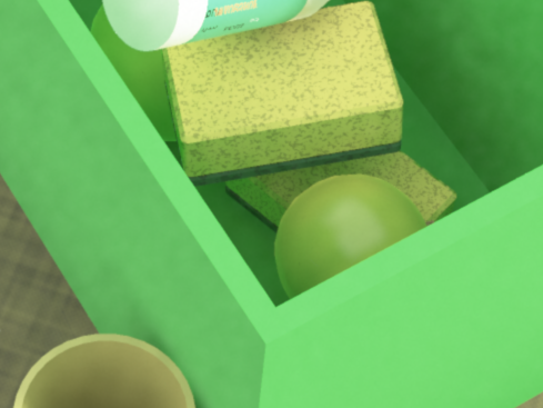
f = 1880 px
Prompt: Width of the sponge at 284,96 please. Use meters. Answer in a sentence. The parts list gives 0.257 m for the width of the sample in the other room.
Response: Edge to edge, the sponge at 284,96 spans 0.061 m.

